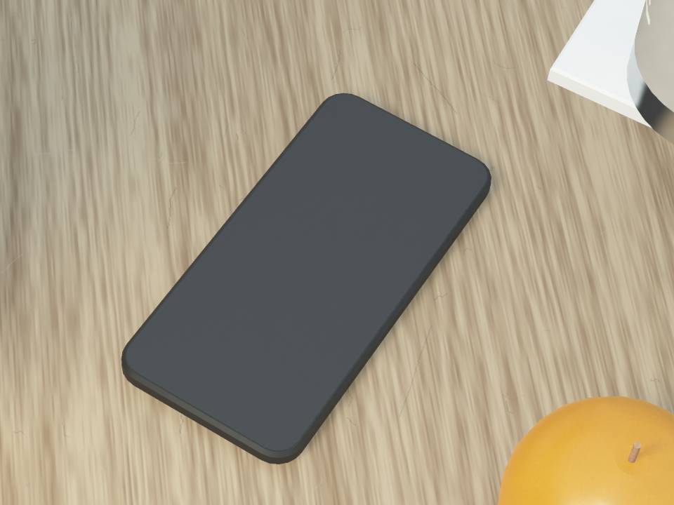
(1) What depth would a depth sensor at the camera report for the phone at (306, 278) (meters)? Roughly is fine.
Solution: 0.78
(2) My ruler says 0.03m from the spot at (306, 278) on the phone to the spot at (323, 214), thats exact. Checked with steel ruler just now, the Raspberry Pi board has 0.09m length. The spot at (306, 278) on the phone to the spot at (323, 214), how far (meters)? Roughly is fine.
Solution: 0.03
